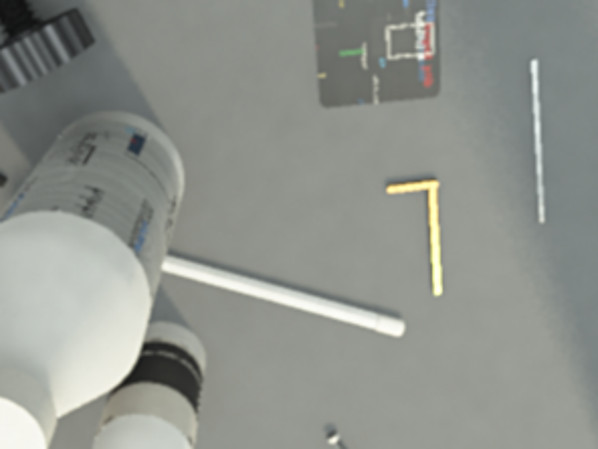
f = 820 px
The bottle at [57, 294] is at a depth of 24 centimeters.
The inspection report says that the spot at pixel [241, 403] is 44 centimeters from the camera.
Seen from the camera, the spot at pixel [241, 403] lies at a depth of 44 centimeters.
